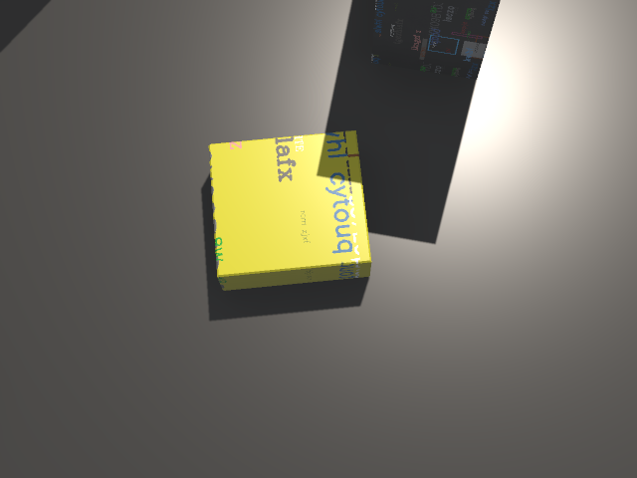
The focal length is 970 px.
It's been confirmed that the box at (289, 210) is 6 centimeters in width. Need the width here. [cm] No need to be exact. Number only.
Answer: 6
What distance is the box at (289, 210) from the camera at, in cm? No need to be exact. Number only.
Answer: 39
